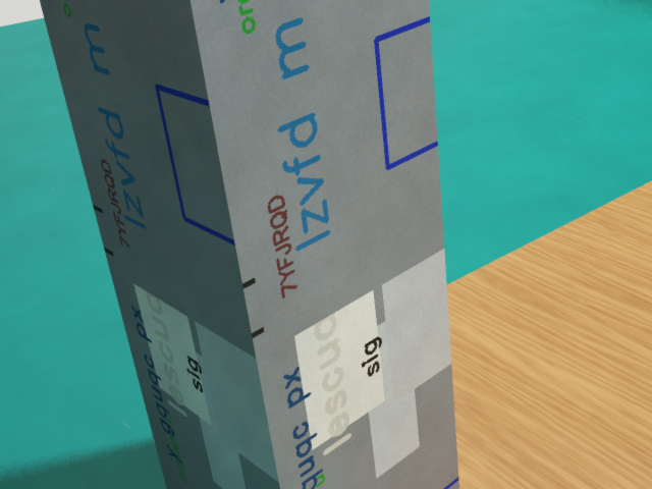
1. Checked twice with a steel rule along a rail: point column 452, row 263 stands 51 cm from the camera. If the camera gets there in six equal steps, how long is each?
That would be 8.5 cm.
